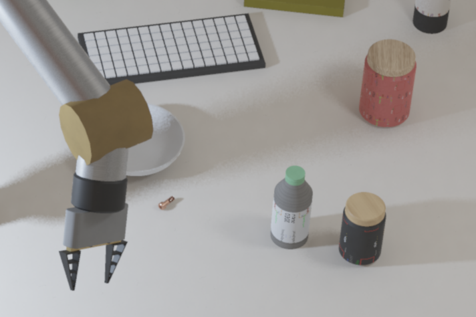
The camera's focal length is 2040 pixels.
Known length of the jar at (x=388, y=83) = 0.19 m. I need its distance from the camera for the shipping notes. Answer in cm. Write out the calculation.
True size = 19.0 cm, as given
Opposite edges: (382, 126), (393, 40)
Apparent size = √((393 − 382)² + (126 − 40)²) = 87 px
Distance = focal length × true size ÷ apparent size = 2040 × 19.0 ÷ 87 = 445.5 cm
